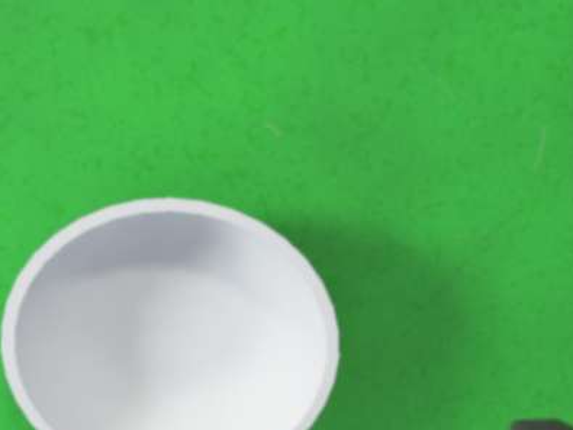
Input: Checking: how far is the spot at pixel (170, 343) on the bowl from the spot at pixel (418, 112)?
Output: 8.8 cm
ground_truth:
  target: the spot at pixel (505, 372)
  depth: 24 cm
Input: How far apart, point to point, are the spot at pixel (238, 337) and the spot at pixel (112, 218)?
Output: 5.5 cm
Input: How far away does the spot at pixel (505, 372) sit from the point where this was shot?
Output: 24 cm
